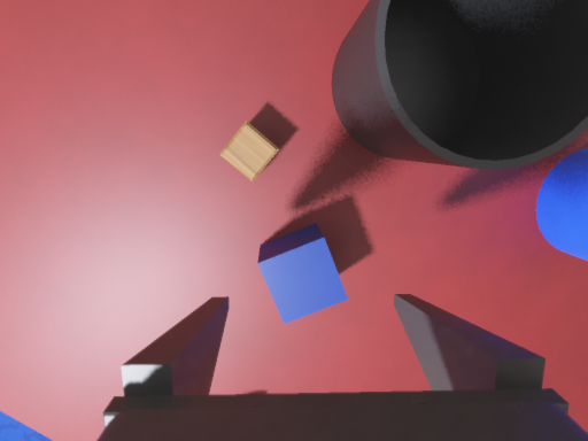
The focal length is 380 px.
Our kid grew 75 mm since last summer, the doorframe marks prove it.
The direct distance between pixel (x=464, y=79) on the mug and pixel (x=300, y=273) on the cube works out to 138 mm.
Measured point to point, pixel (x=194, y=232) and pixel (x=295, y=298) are 72 mm apart.
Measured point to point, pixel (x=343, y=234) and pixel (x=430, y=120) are 80 mm apart.
